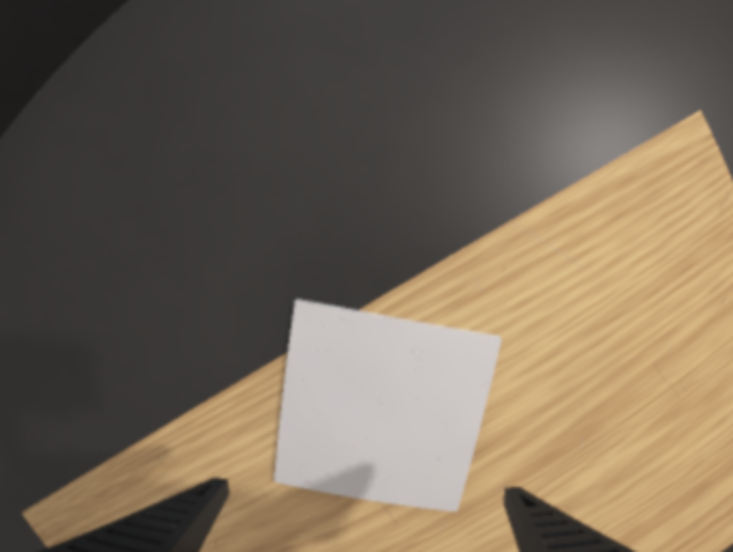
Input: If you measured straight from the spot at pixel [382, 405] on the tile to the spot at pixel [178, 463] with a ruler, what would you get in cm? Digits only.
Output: 11.4
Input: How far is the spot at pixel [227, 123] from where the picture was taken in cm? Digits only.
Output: 19.7
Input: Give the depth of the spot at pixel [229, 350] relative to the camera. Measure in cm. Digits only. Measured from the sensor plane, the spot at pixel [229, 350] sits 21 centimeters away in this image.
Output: 21
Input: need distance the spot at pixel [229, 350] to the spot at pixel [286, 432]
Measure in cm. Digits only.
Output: 4.6
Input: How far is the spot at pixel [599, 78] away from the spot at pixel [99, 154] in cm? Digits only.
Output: 24.5
